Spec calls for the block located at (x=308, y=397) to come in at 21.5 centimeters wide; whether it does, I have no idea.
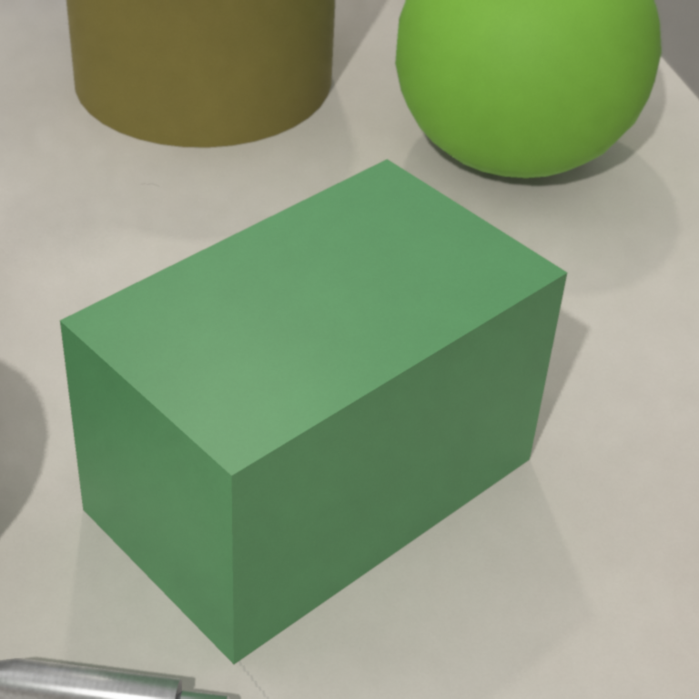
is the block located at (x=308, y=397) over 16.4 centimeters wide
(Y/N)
N
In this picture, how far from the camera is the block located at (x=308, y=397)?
around 26.7 centimeters
